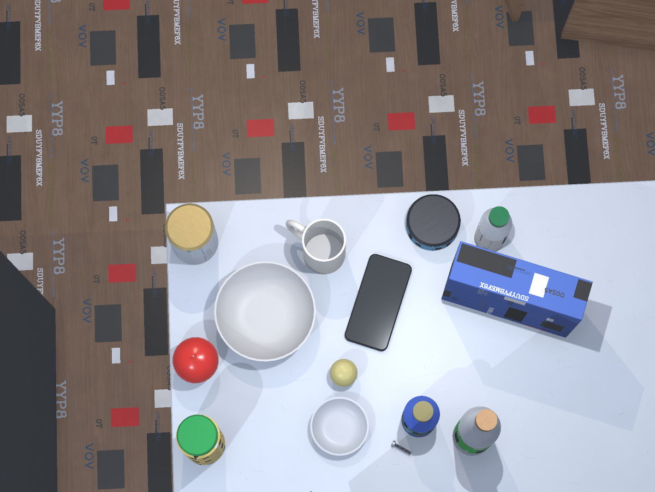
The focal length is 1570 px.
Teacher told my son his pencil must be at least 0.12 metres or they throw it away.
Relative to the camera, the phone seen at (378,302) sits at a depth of 2.46 metres.
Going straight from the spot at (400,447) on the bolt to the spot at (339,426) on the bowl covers 0.1 metres.
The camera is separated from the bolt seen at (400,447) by 2.42 metres.
